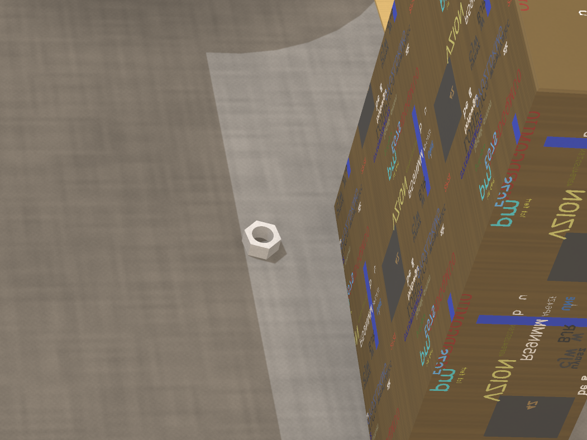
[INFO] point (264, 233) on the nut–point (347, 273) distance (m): 0.037
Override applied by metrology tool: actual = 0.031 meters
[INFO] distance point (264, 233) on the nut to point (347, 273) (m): 0.031
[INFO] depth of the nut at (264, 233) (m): 0.77
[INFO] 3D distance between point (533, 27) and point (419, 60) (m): 0.101
